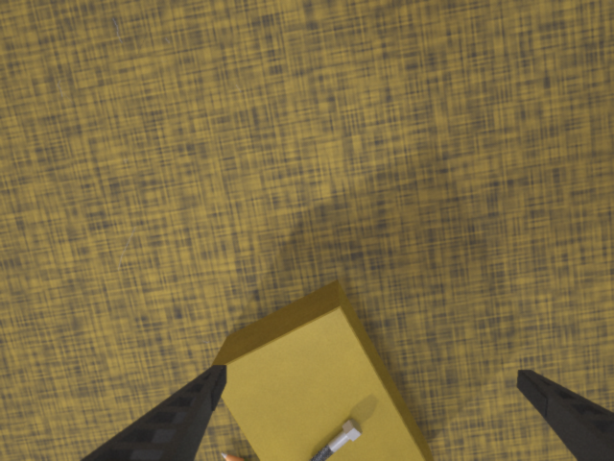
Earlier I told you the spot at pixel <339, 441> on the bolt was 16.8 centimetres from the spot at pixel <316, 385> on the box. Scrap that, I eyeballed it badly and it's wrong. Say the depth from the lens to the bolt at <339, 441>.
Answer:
23.2 centimetres
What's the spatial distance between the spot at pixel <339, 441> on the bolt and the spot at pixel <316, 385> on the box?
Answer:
3.1 centimetres
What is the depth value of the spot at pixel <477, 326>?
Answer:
28.1 centimetres
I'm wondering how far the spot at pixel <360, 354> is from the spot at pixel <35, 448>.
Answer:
25.2 centimetres
